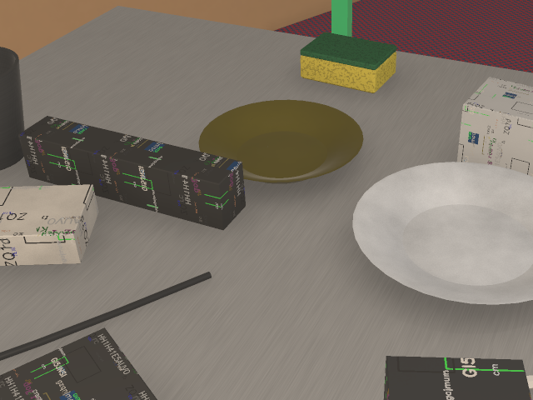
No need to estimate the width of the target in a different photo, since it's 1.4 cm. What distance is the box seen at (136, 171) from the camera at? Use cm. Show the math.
True size ≈ 5.6 cm
Opposite edges: (124, 202), (139, 137)
Size in pixels = √((139 − 124)² + (202 − 137)²) = 67 px
Focal length ≈ 760 px
Distance from the camera = focal length × true size / size in pixels = 760 × 5.6 / 67 = 63.5 cm
